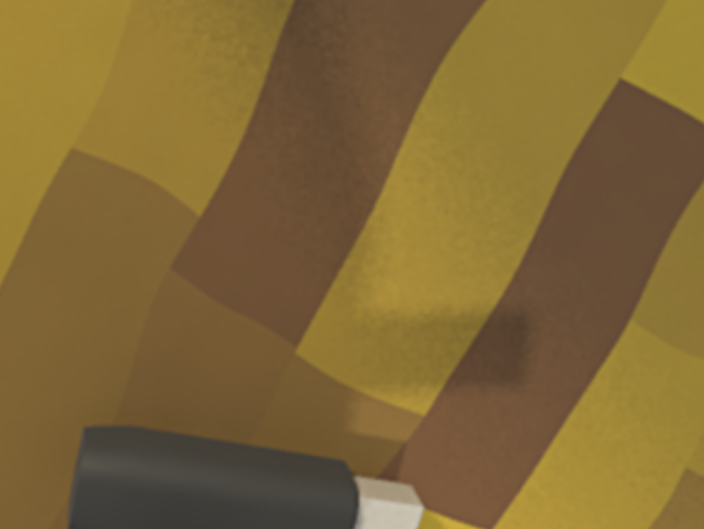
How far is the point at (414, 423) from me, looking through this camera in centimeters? Approx. 15.7 centimeters
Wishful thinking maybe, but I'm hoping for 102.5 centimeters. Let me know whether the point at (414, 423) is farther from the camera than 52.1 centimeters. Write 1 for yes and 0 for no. 0
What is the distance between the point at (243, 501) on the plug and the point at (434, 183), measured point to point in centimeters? Approx. 4.9 centimeters
